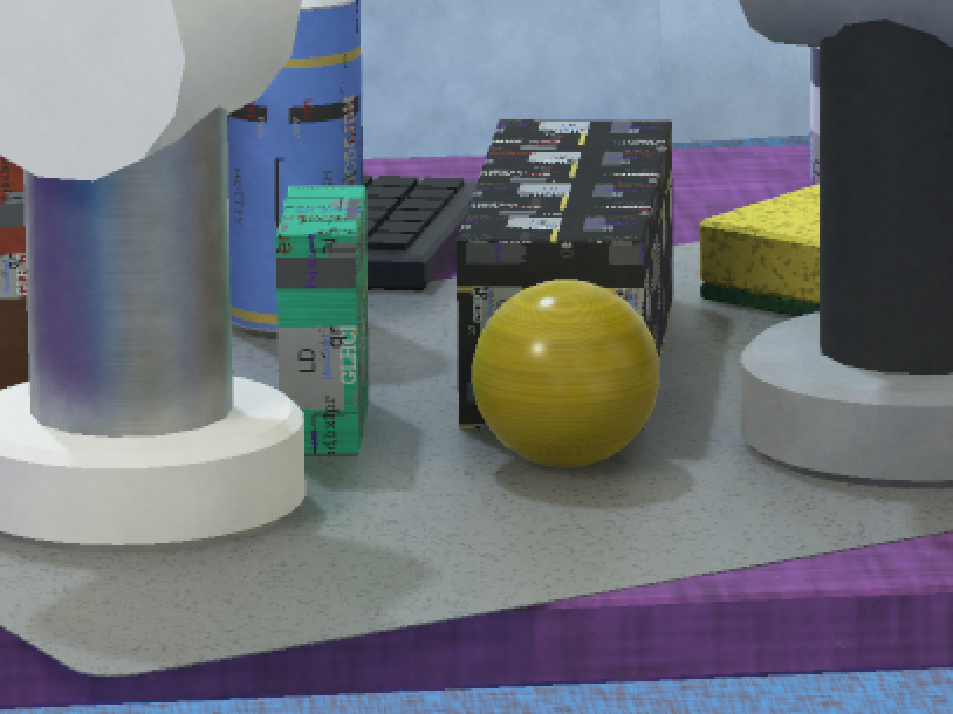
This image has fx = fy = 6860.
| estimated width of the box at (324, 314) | 3 cm |
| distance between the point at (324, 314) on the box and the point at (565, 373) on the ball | 10 cm |
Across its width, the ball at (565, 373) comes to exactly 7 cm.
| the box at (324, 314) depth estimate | 262 cm |
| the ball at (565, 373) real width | 7 cm |
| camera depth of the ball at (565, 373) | 258 cm |
